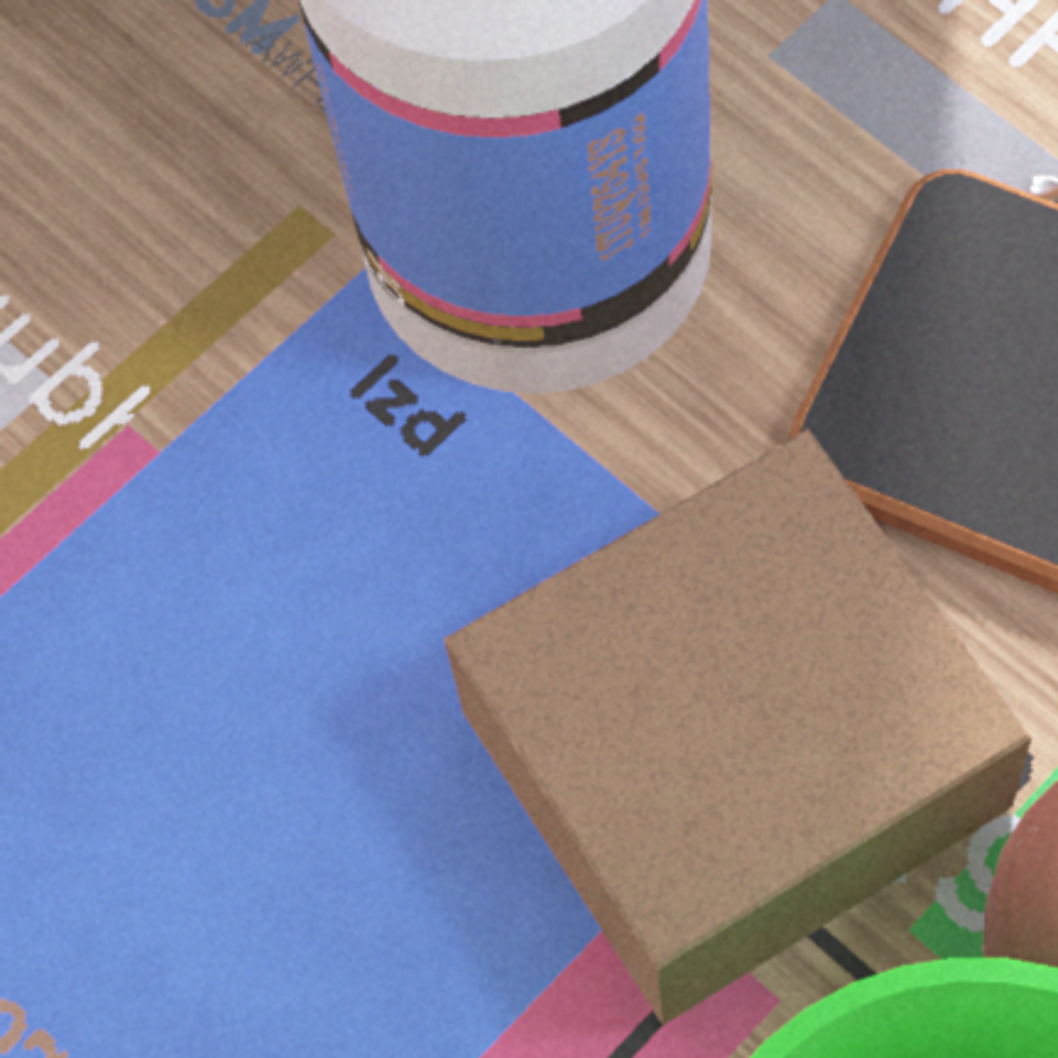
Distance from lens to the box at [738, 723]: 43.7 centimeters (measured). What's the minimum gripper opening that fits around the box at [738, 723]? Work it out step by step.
Distance = 43.7 cm (as stated)
Endpoints: (543, 838), (928, 598)
Apparent size = √((928 - 543)² + (838 - 598)²) = 454 px
Focal length ≈ 2750 px
True size = distance × apparent size / focal length = 43.7 × 454 / 2750 = 7.2 cm
